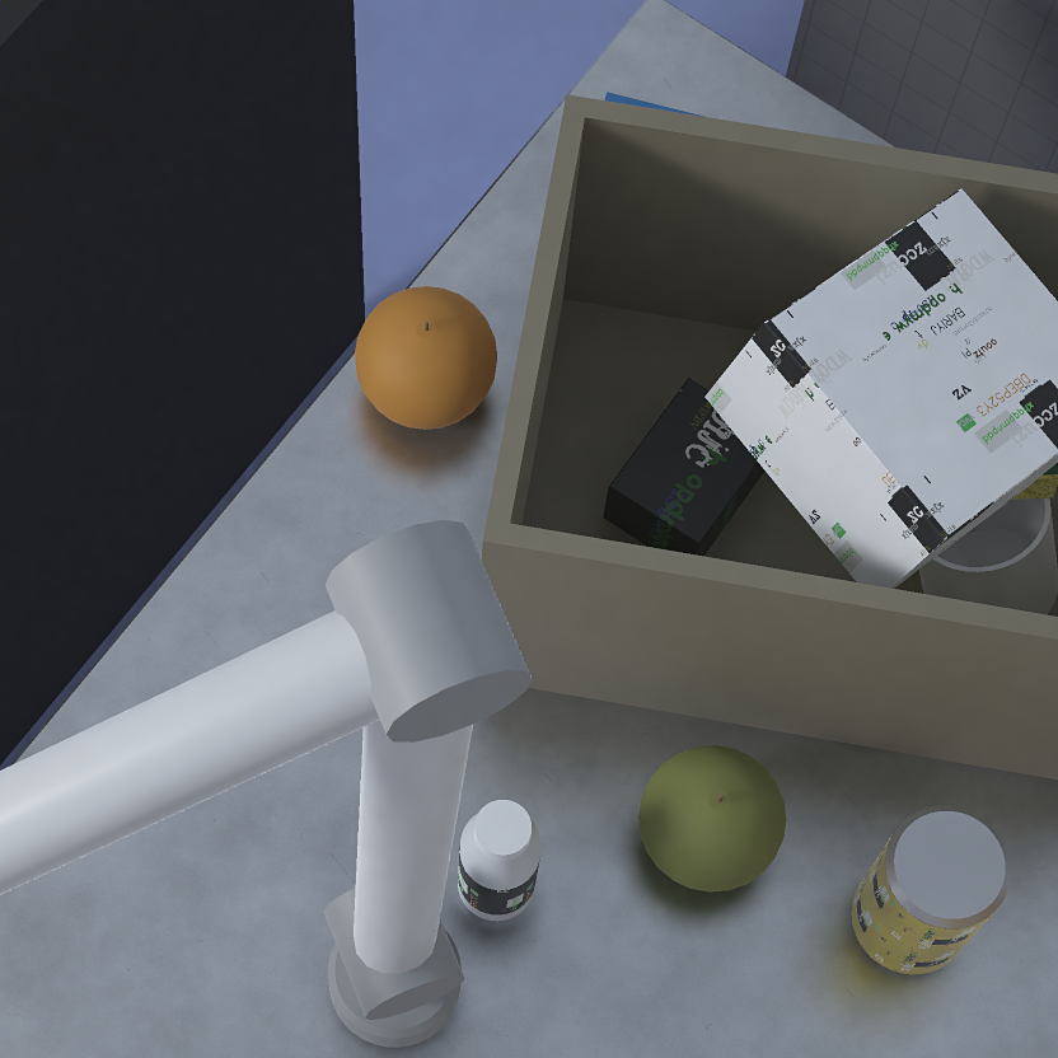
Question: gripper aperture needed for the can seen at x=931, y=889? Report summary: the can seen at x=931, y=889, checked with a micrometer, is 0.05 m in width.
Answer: 0.05 m.

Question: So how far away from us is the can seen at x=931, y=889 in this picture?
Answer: 1.11 m.

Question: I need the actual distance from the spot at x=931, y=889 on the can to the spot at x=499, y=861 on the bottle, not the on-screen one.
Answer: 0.18 m.

